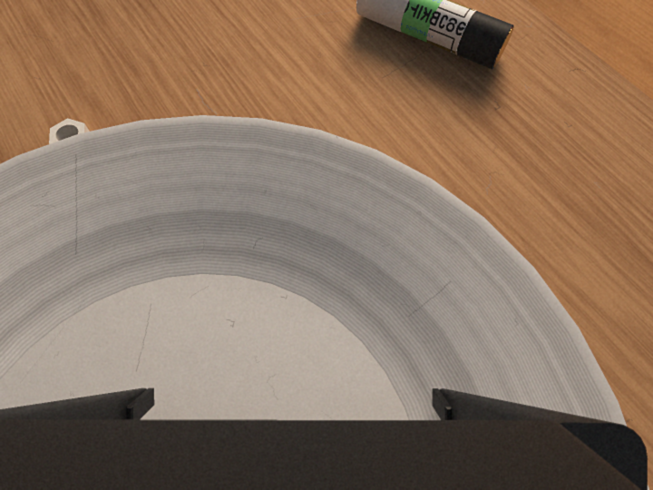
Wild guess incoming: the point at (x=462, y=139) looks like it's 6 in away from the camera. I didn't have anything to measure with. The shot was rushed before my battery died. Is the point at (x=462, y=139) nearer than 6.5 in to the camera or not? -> no
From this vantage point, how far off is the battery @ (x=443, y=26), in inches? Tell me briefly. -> 8.1 in or so.
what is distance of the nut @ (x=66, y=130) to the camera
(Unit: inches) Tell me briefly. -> Estimated at 7.6 in.
